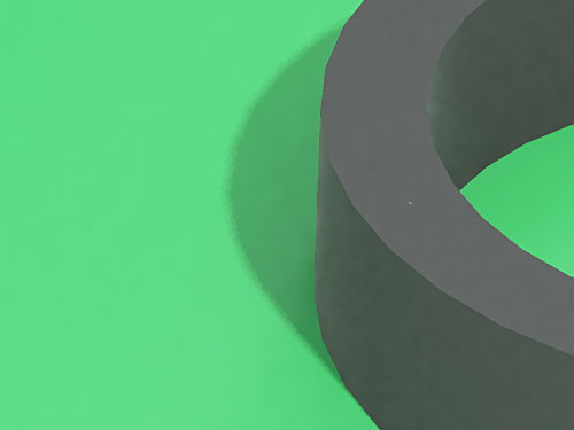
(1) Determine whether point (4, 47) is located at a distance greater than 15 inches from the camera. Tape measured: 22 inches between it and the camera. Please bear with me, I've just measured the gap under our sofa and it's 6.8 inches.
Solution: yes
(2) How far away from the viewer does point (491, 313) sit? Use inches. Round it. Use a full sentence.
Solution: The range from the camera to point (491, 313) is 19 inches.
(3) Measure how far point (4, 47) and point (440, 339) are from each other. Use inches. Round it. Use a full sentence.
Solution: The distance from point (4, 47) to point (440, 339) is 3 inches.
